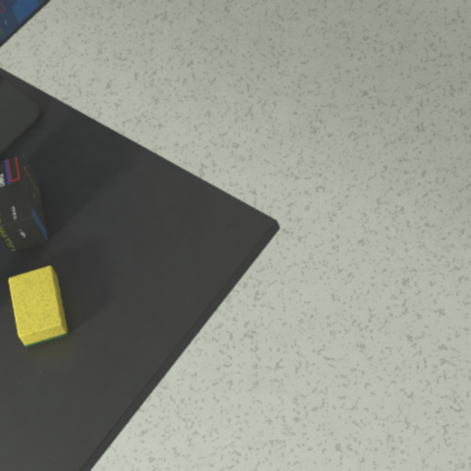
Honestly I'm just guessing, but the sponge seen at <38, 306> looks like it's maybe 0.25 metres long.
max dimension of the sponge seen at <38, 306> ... 0.12 metres
